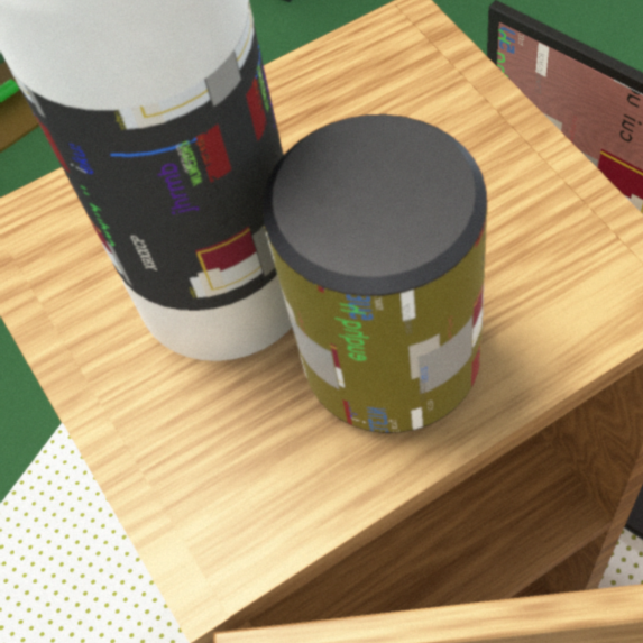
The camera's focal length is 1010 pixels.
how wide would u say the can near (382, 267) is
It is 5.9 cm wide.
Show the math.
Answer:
Physical size = 5.9 cm (as stated)
No estimate is needed, so the answer is 5.9 cm.
